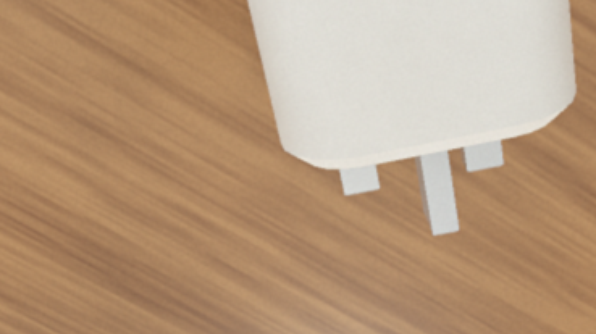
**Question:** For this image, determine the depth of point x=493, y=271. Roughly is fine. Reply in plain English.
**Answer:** Close to 6 inches.

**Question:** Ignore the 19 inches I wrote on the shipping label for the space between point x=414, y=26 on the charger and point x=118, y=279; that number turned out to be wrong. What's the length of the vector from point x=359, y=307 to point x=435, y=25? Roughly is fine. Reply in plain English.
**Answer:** That's roughly 3 inches.

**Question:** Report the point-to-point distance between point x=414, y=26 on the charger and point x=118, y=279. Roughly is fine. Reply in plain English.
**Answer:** Estimated: 3 inches.

